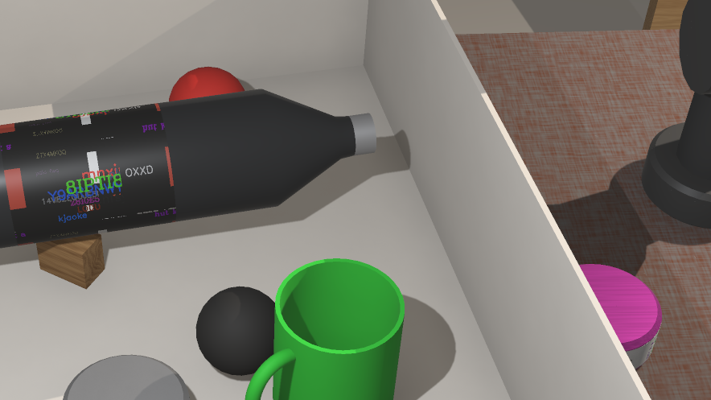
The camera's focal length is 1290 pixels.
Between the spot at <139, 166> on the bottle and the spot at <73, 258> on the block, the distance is 9.8 centimetres.
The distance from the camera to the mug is 82.3 centimetres.
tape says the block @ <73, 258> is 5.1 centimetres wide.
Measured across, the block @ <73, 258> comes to 5.1 centimetres.
